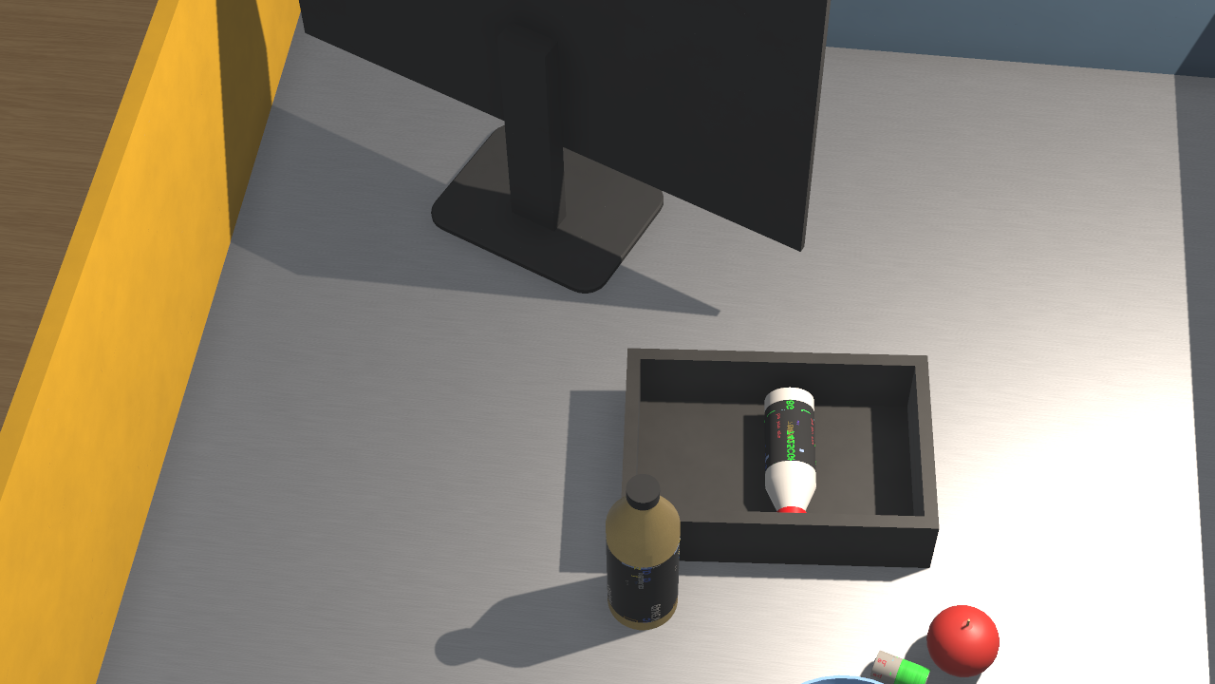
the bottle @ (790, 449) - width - 0.05 m
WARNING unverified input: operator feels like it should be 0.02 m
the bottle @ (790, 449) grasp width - 0.05 m
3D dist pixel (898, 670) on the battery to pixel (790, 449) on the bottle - 0.24 m
